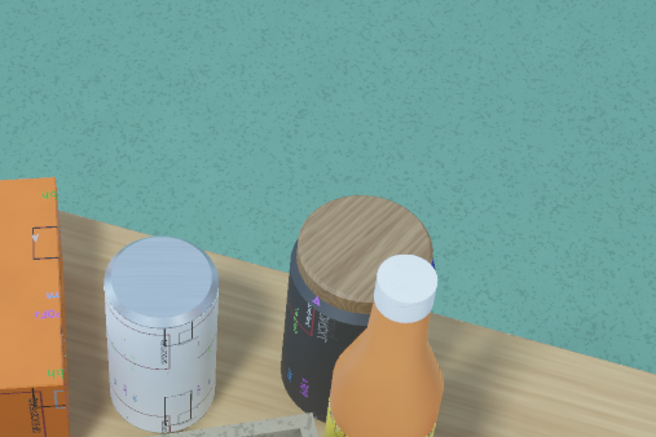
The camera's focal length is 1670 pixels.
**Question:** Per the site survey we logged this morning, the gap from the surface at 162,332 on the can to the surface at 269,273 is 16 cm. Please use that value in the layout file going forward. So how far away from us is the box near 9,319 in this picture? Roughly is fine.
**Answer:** 84 cm from the camera.

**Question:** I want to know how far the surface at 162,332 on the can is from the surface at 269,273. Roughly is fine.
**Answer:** I'll go with the given 16 cm.

